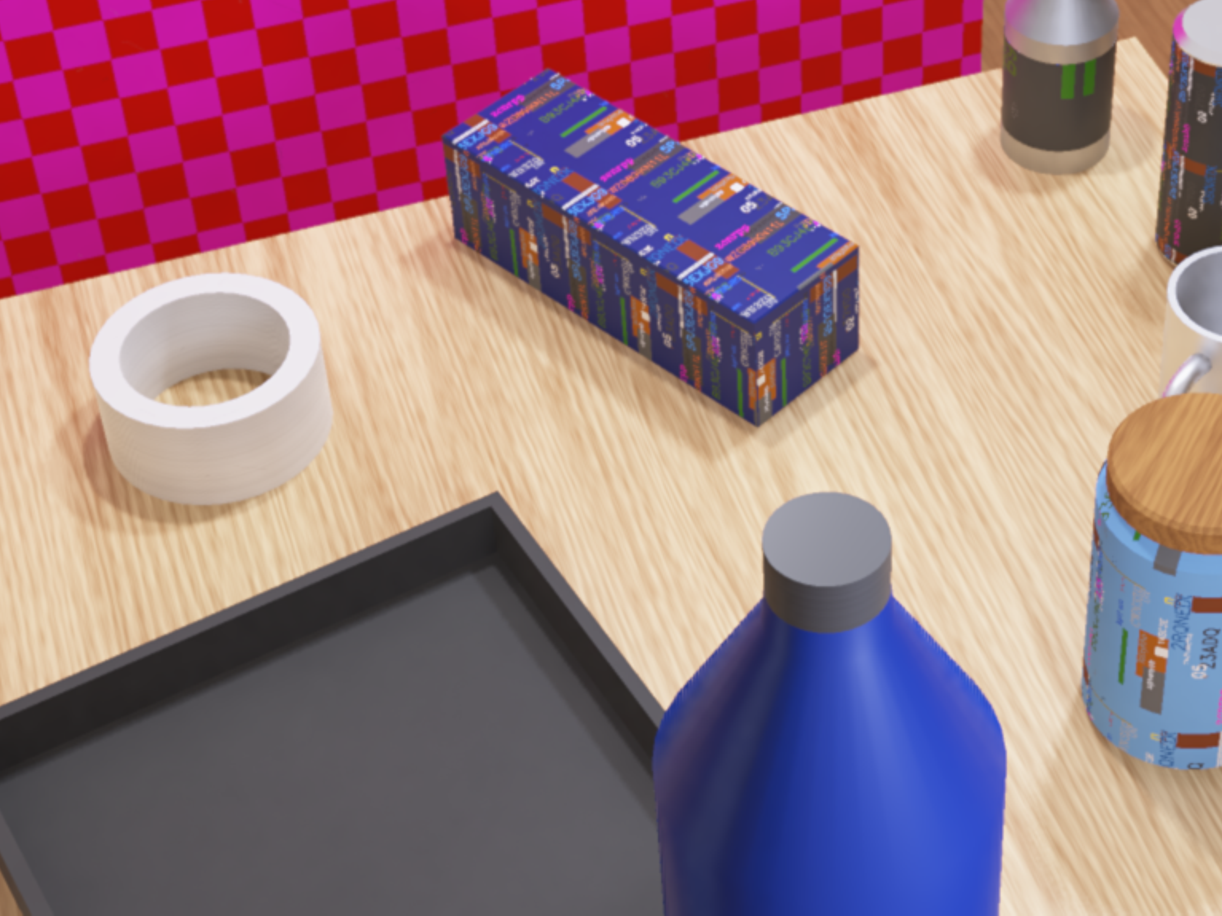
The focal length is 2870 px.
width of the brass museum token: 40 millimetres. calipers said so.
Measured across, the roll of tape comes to 99 millimetres.
